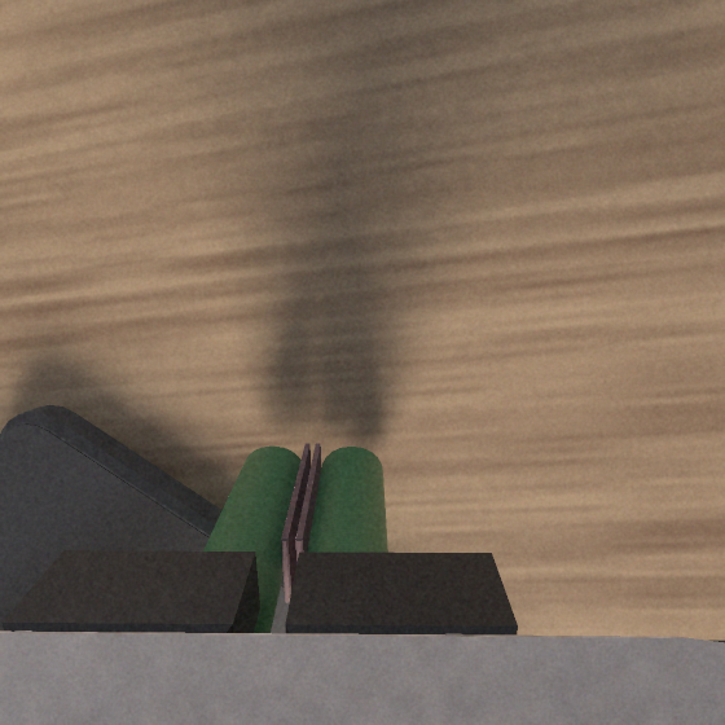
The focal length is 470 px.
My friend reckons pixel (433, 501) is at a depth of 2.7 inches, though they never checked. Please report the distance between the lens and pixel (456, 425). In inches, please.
3.6
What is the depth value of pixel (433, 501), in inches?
3.7
